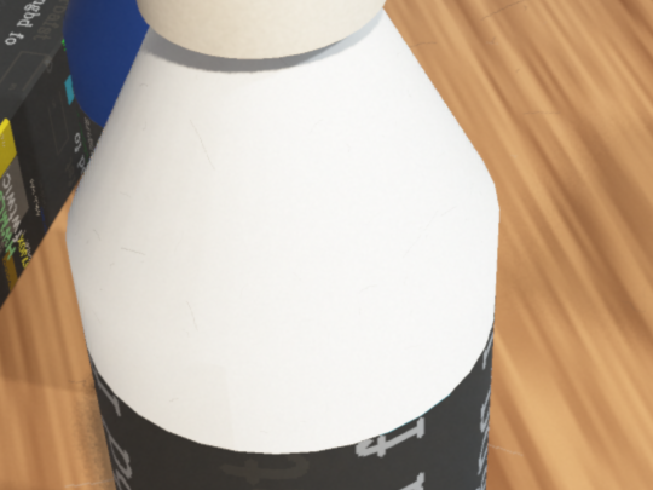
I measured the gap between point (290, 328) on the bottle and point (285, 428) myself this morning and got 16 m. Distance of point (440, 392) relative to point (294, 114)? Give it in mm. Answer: 45 mm
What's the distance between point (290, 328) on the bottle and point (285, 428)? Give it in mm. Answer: Roughly 16 mm. The 16 m figure must have the wrong number or unit.
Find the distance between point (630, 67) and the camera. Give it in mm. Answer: 419 mm
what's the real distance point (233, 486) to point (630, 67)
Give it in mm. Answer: 242 mm
